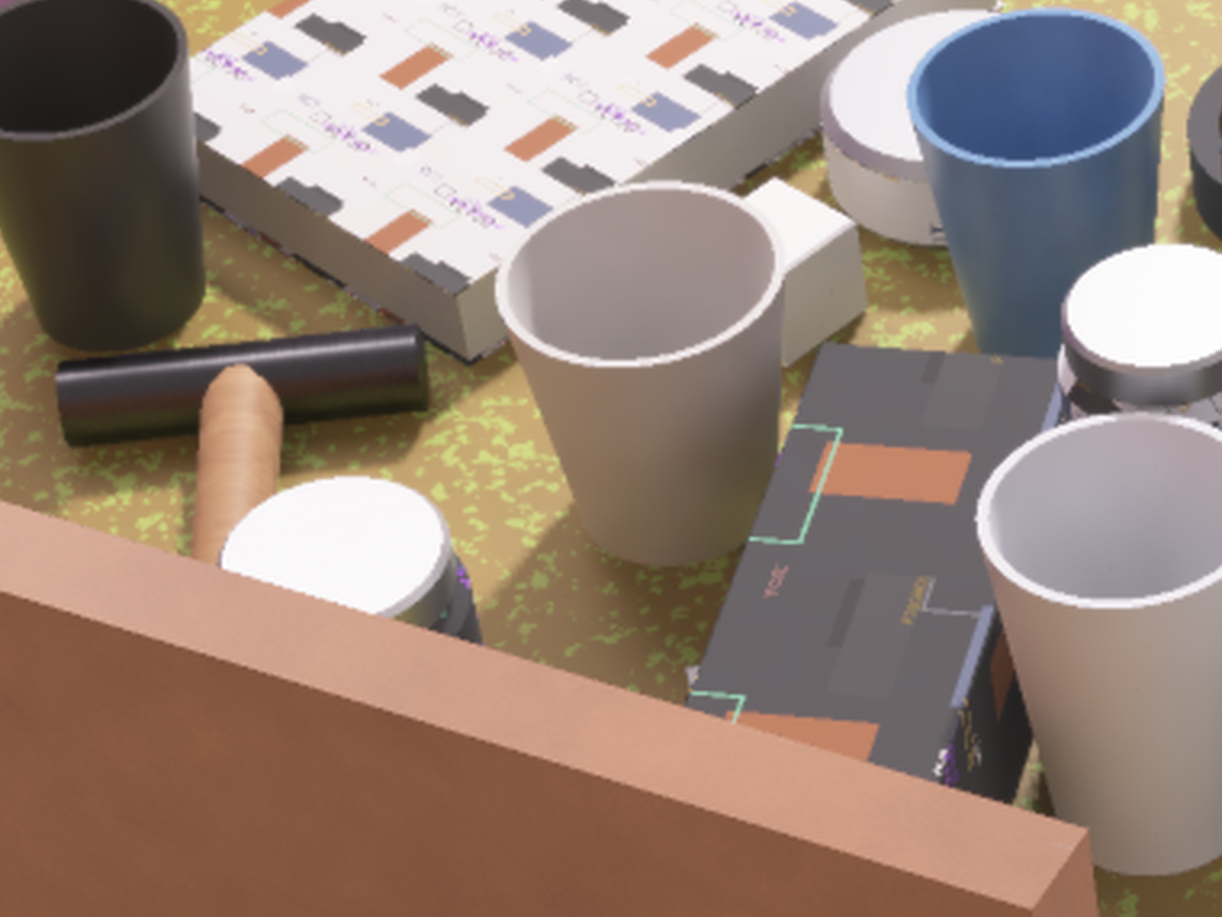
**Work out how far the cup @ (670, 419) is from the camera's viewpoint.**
1.72 m

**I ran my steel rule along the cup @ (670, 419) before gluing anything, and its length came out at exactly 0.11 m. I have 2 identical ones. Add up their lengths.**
0.22 m

